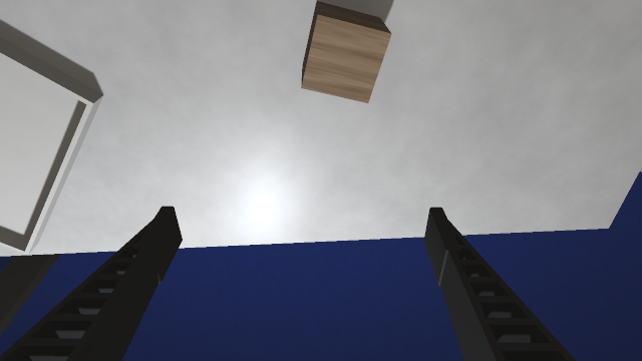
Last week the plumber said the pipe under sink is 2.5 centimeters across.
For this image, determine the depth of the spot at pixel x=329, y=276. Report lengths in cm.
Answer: 166.2 cm.
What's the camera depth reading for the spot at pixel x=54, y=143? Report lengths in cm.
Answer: 33.5 cm.
